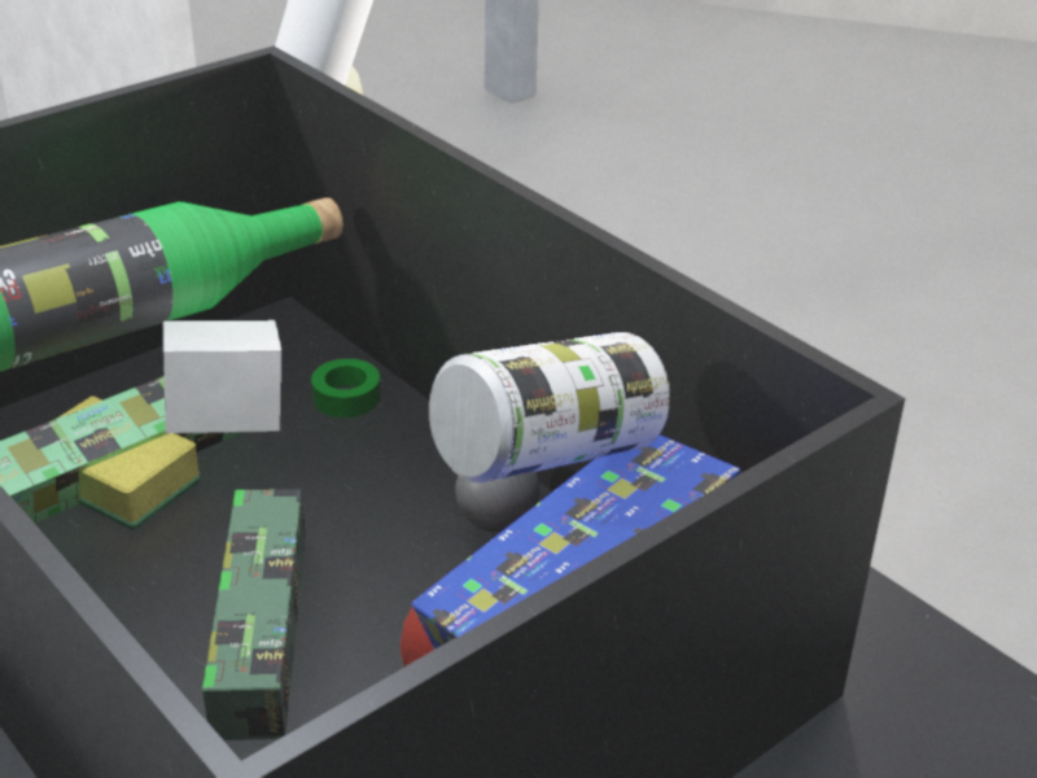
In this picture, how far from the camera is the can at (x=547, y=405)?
About 73.6 centimeters.
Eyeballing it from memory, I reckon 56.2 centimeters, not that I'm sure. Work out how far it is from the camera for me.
Depth: 73.6 centimeters.
